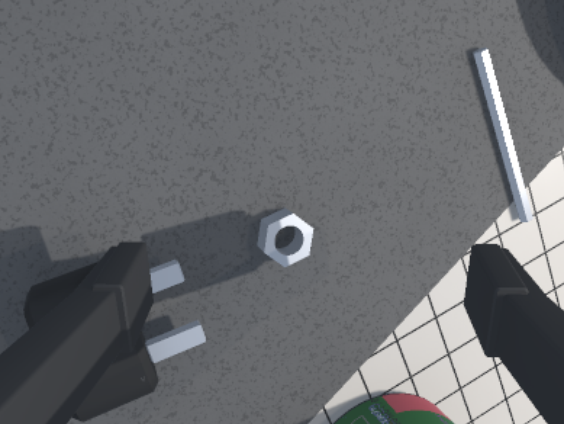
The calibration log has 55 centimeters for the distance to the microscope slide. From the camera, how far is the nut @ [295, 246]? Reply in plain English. Relative to the camera, the nut @ [295, 246] sits at a depth of 20 centimeters.
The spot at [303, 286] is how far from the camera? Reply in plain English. The z-distance from the camera to the spot at [303, 286] is 20.9 centimeters.
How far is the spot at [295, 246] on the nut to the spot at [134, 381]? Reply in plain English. The spot at [295, 246] on the nut and the spot at [134, 381] are 6.7 centimeters apart.
